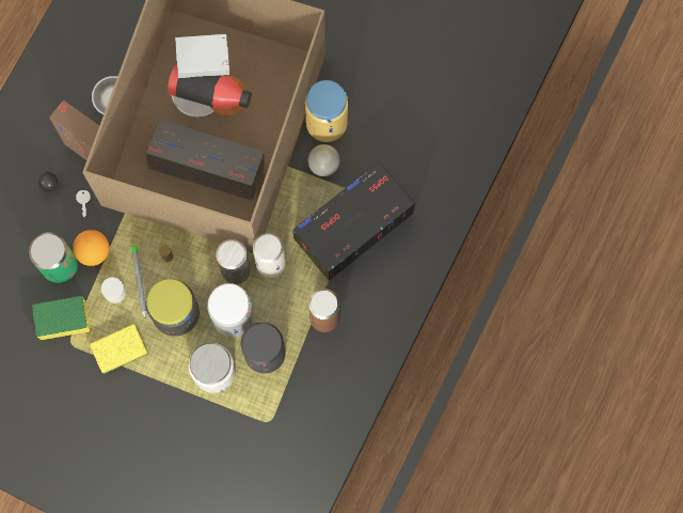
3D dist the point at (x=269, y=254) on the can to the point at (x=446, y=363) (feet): 3.6
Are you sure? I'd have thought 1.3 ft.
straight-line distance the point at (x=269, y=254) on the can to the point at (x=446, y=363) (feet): 3.6
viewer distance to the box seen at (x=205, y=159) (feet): 9.2
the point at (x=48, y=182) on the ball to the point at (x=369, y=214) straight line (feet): 1.9
